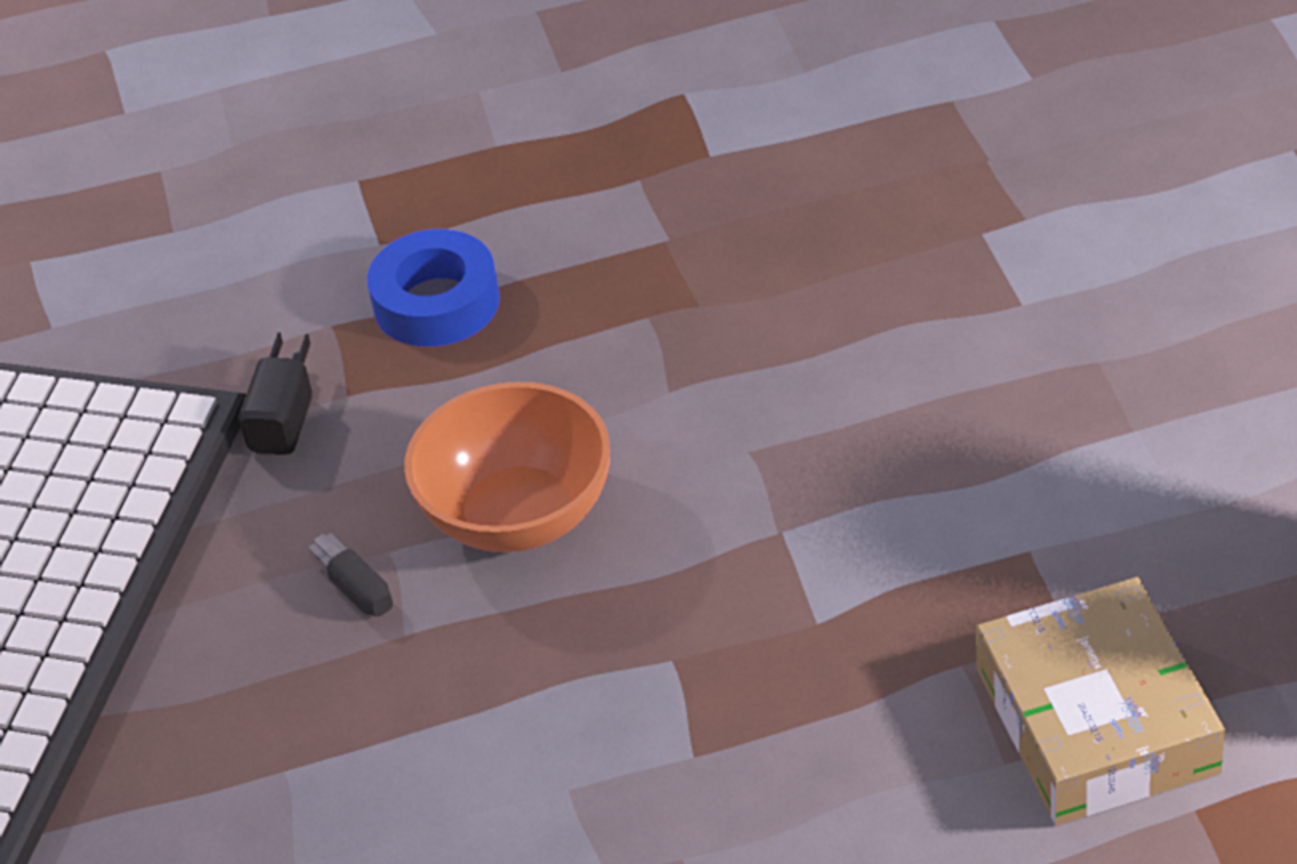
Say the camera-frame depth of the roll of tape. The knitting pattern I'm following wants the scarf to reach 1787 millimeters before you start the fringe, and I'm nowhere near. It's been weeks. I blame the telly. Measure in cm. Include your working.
Physical size ≈ 5.7 cm
Opposite edges: (371, 301), (495, 273)
Size in the image = sqrt((495 - 371)^2 + (301 - 273)^2) = 127 px
Focal length ≈ 3060 px
Distance = focal length * physical size / size in the image = 3060 * 5.7 / 127 = 137.3 cm
